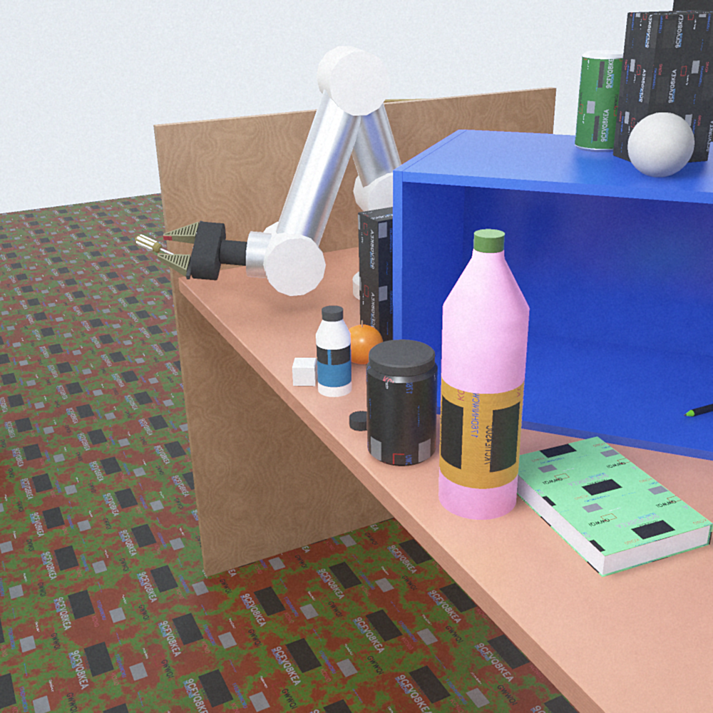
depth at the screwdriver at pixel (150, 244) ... 57 inches.
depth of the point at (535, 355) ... 52 inches.
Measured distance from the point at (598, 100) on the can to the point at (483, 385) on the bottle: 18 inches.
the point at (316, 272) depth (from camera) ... 56 inches.
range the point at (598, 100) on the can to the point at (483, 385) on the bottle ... 18 inches.
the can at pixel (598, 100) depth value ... 43 inches.
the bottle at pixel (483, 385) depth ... 34 inches.
